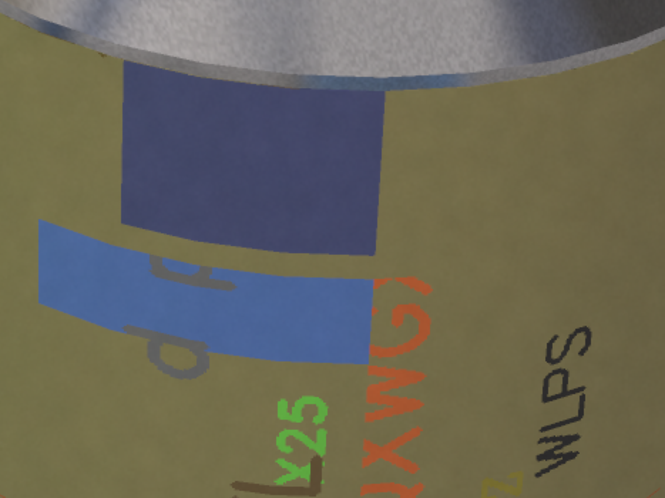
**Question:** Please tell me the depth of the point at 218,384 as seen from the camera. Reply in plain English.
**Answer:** The camera depth at the point at 218,384 is 24.7 cm.

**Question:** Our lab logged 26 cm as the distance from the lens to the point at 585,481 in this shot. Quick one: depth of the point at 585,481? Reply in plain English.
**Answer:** The distance between the lens and the point at 585,481 is 26 cm.

